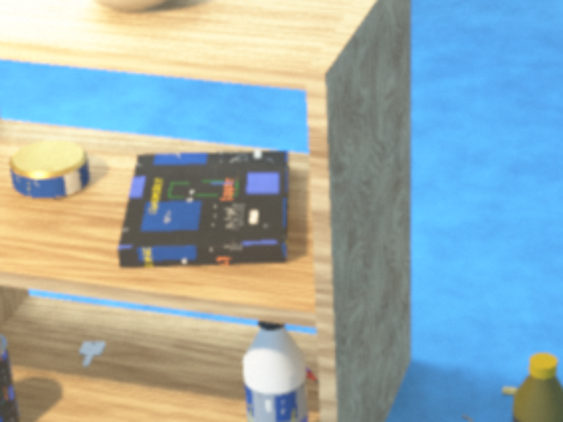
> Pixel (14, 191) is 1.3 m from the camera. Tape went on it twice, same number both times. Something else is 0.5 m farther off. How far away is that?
1.8 m
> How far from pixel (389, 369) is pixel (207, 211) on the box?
0.24 m
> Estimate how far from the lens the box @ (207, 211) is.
1.22 m
